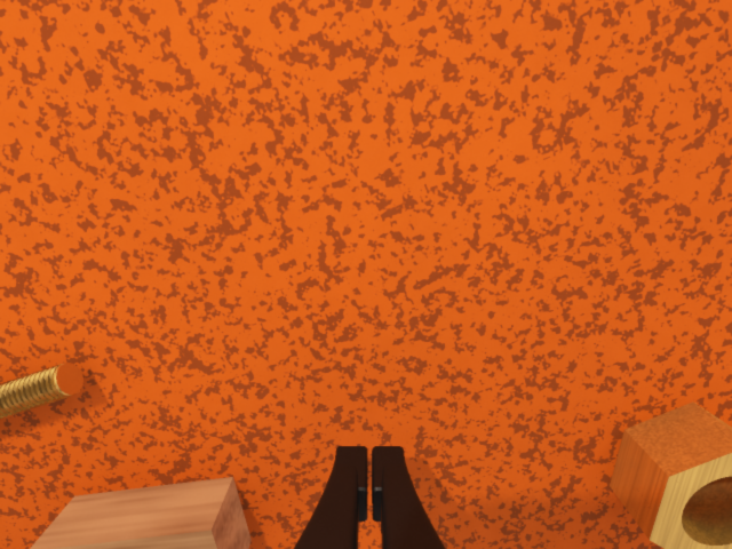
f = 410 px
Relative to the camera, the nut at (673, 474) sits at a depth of 11.2 centimetres.
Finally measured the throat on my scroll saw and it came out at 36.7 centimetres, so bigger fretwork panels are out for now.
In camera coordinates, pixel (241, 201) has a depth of 11.1 centimetres.
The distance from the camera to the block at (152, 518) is 12.5 centimetres.
